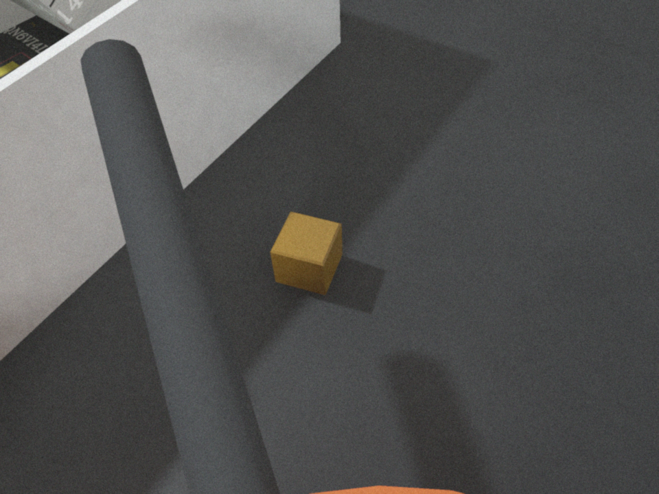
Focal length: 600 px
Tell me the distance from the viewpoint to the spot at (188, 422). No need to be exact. ~15 cm
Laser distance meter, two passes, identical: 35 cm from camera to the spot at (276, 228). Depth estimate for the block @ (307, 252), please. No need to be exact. ~30 cm
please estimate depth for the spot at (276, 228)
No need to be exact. 35 cm
